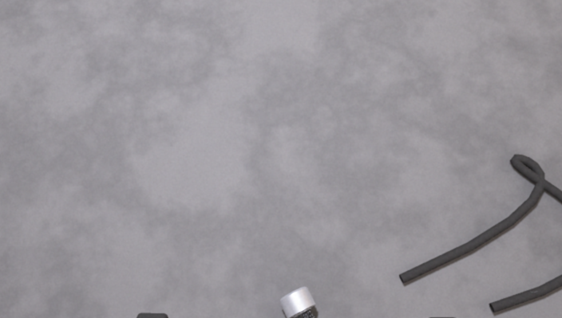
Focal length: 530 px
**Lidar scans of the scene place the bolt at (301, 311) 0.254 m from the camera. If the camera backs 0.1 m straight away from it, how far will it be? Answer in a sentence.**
It works out to 0.354 m.

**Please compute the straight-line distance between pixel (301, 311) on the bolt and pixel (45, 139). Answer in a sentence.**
A straight line from pixel (301, 311) on the bolt to pixel (45, 139) would be 0.174 m long.

